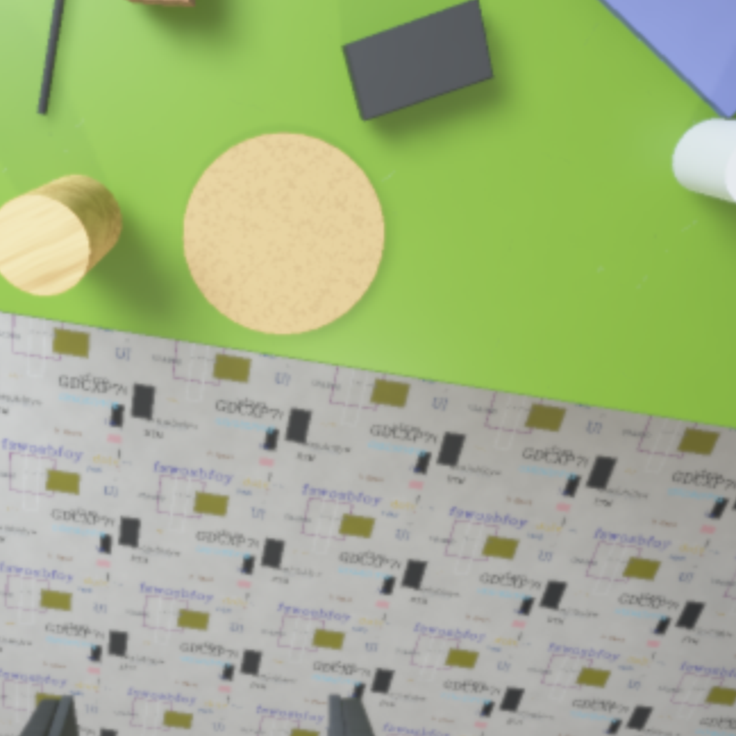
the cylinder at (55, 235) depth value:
288 mm
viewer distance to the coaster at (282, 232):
362 mm
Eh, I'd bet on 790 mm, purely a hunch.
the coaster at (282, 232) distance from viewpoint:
362 mm
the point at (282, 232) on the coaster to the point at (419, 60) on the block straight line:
100 mm
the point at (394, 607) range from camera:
1522 mm
